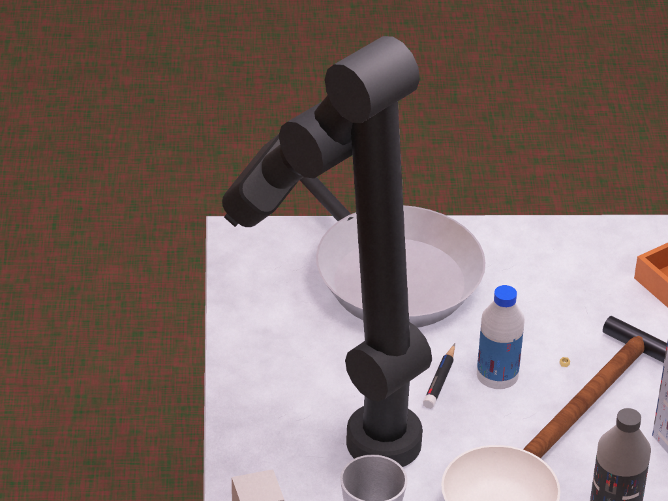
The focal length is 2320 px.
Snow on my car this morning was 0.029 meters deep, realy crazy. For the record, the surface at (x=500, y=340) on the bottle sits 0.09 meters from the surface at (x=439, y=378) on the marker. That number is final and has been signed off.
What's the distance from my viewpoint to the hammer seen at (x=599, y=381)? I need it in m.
2.63
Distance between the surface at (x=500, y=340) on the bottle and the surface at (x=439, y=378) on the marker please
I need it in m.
0.09
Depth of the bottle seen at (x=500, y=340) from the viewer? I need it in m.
2.6
